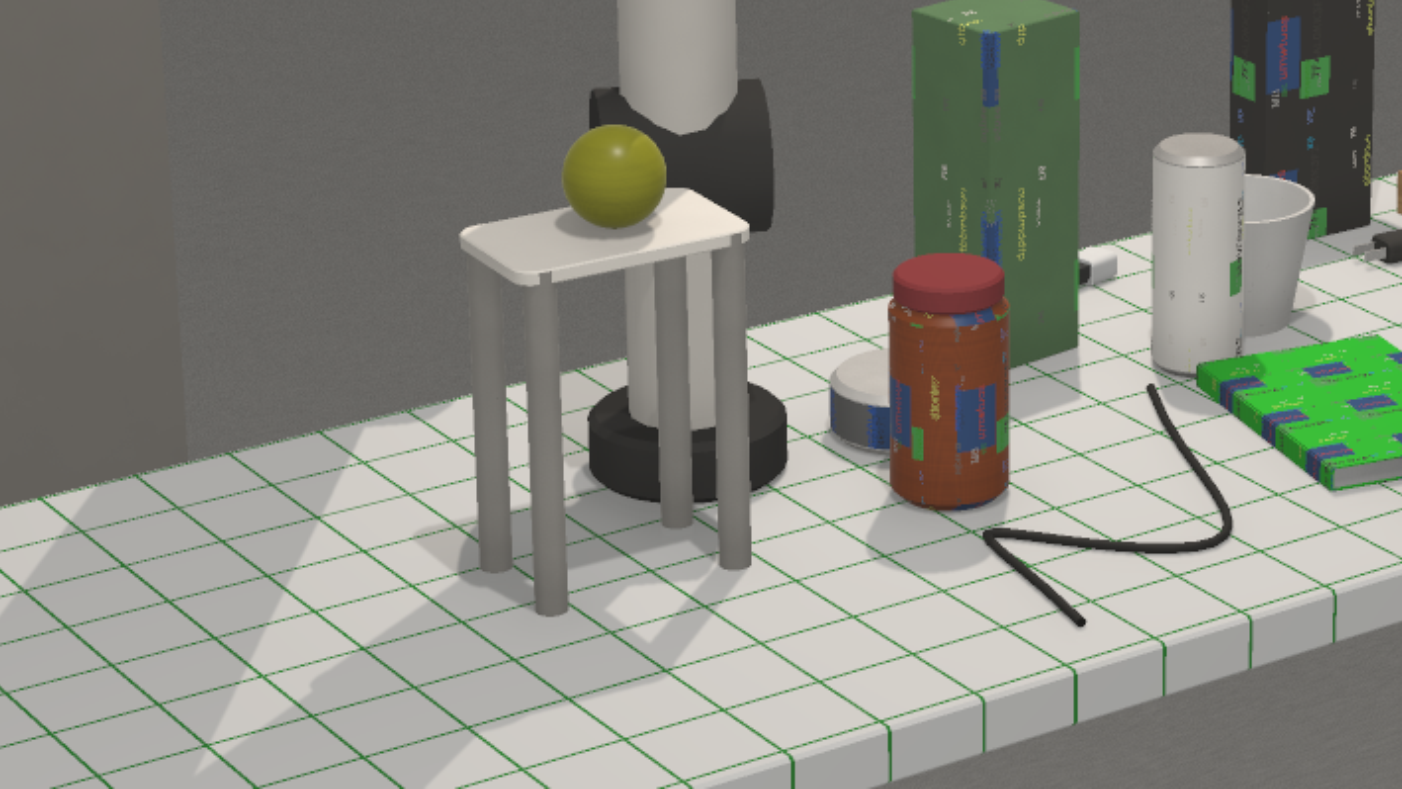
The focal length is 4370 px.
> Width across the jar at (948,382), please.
It's about 0.06 m across.
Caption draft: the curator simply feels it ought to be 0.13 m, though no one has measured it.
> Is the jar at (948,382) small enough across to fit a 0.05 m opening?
No
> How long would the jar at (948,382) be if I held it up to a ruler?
It's about 0.14 m long.
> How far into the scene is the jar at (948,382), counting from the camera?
Roughly 2.3 m from the viewpoint.
